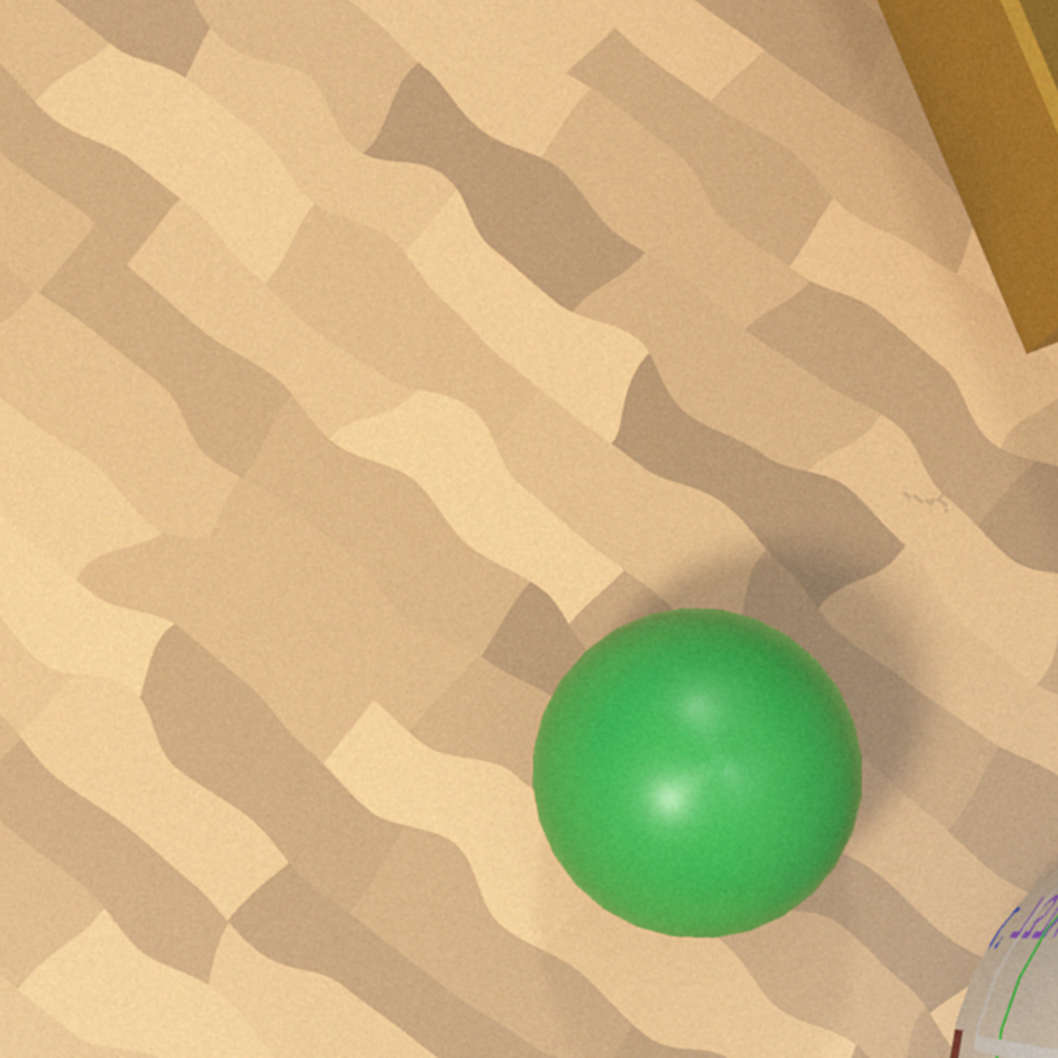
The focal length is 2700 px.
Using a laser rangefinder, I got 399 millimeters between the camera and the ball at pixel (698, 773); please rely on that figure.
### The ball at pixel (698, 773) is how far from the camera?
Depth: 399 millimeters.

